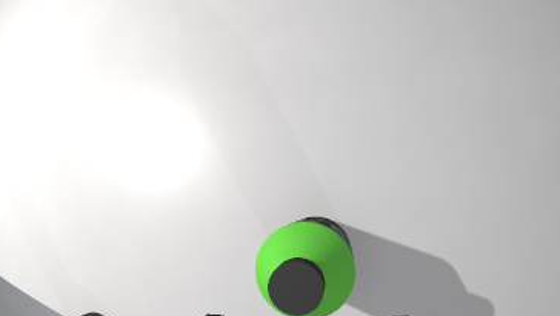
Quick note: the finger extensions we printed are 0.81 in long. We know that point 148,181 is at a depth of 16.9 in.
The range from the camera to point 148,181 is 16.9 in.
